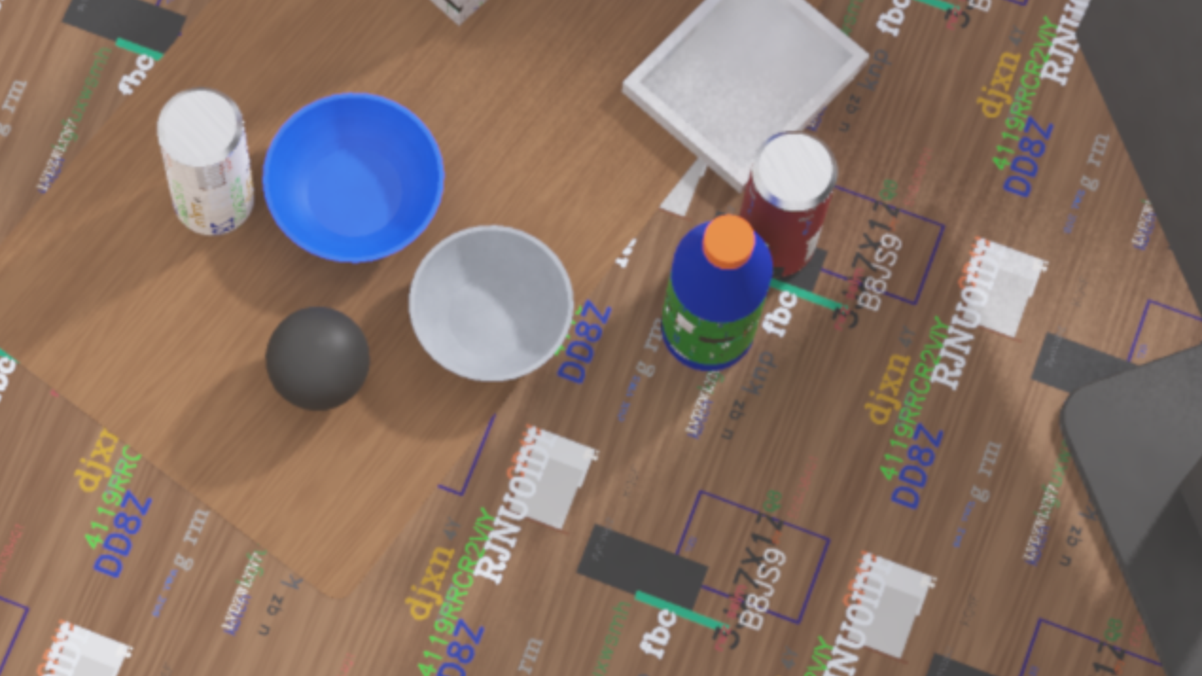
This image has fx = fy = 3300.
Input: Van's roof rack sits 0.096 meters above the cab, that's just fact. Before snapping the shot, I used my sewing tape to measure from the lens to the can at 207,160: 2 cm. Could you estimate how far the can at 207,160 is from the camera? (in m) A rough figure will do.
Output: It looks closer to 2 meters, so I'd double-check that 2 cm.
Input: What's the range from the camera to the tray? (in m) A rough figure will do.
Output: 2.2 meters
